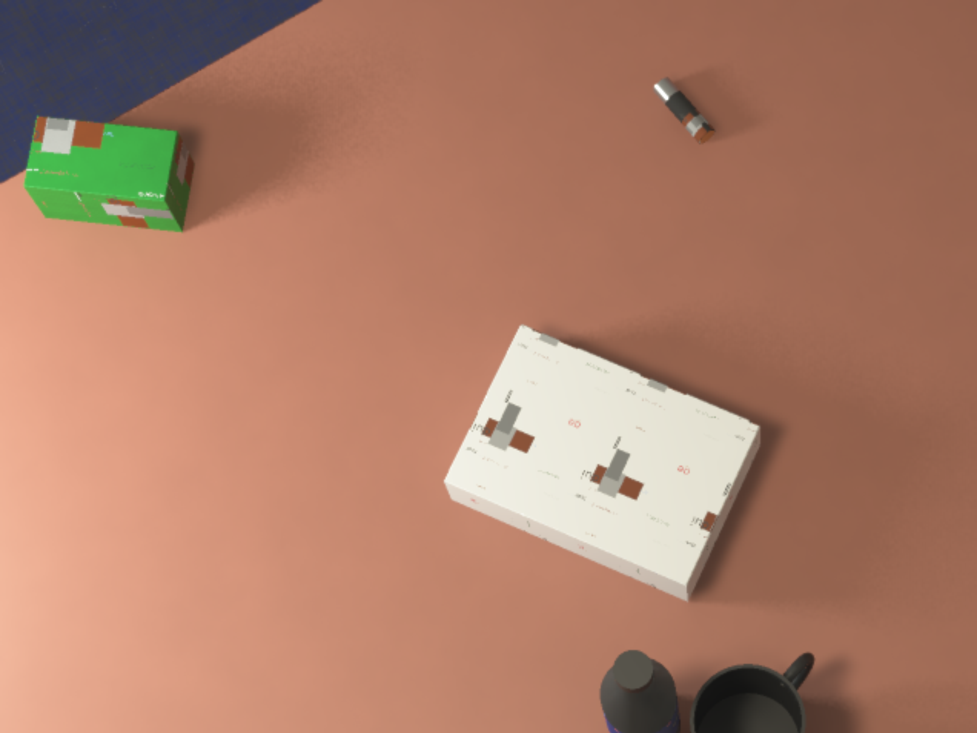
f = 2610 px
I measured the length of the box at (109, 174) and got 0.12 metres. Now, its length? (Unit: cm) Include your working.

Actual size = 12.0 cm, as given
No estimate is needed, so the answer is 12.0 cm.
